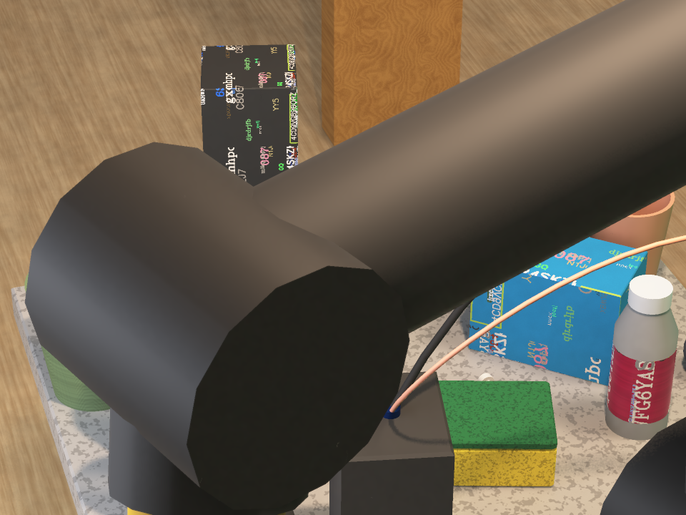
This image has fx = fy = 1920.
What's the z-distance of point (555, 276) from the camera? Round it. Looks like 140 centimeters.
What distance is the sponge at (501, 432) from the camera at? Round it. Its depth is about 132 centimeters.
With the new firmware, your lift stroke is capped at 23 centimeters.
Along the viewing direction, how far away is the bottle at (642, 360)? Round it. Approximately 134 centimeters.
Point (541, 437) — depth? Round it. The depth is 132 centimeters.
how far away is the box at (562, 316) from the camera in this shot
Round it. Roughly 141 centimeters.
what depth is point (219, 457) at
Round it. Close to 72 centimeters.
